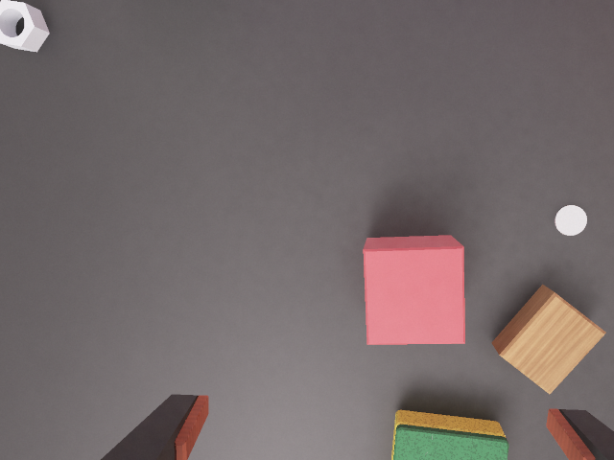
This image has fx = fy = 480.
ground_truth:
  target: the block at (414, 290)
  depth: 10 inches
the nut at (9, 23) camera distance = 12.9 inches
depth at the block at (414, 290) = 10 inches
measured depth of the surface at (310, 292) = 12.5 inches
